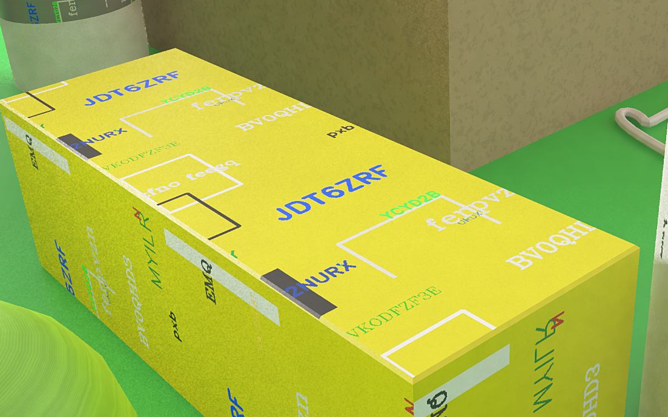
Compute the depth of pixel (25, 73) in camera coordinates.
About 51.1 cm.

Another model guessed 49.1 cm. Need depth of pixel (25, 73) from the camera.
About 51.1 cm.

